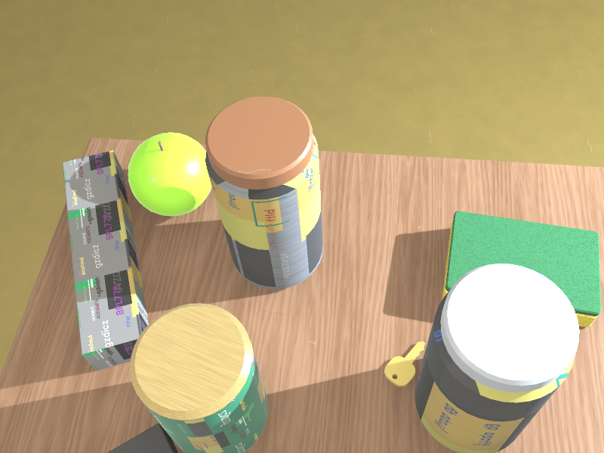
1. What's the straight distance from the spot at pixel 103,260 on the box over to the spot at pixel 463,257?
284 mm
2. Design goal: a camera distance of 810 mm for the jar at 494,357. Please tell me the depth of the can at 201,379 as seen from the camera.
383 mm
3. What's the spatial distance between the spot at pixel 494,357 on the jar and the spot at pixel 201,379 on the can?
166 mm
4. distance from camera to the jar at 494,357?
347 mm
